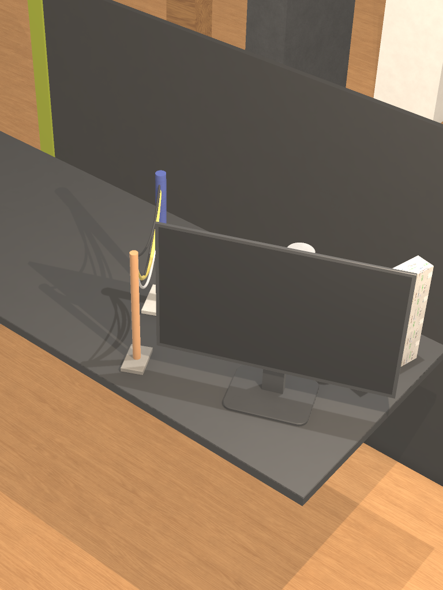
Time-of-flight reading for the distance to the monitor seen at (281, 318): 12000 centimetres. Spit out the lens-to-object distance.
It looks closer to 259 centimetres, so I'd double-check that 12000 centimetres.
